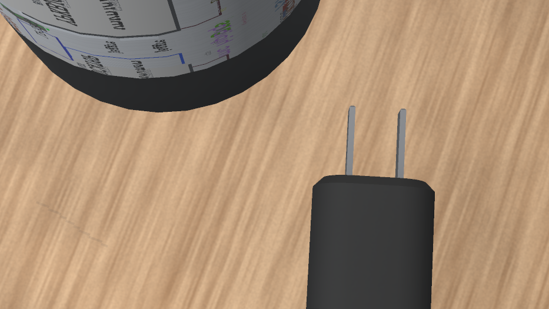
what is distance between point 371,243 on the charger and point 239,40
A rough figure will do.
~6 cm
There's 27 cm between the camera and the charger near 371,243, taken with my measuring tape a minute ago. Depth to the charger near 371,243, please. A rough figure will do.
27 cm
